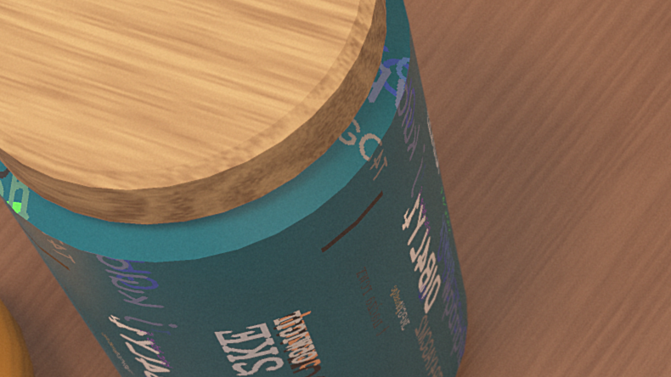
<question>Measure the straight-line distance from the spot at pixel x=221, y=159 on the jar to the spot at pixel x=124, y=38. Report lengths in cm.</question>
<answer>2.8 centimetres</answer>
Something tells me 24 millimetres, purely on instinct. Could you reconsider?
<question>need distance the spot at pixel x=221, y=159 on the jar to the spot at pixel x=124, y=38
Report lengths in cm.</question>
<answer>2.8 centimetres</answer>
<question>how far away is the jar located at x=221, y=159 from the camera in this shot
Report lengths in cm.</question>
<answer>25.4 centimetres</answer>
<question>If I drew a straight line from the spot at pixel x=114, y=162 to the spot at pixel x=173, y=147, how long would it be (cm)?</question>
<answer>0.9 centimetres</answer>
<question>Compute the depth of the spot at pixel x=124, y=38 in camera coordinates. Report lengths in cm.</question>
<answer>26.7 centimetres</answer>
